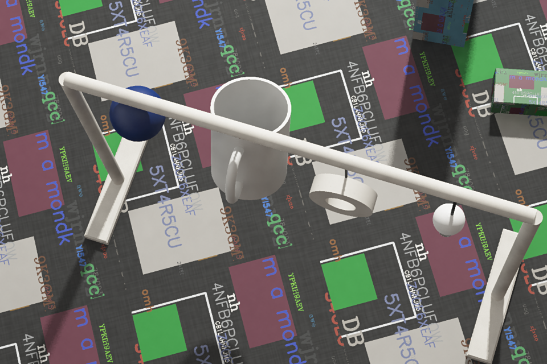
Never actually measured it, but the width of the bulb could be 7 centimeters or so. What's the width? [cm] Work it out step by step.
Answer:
Distance ≈ 131.4 cm
Edges: (434, 226), (462, 212)
Span in the image = √((462 − 434)² + (226 − 212)²) = 31 px
Focal length ≈ 1320 px
Actual span = distance × span in the image / focal length = 131.4 × 31 / 1320 = 3.1 cm
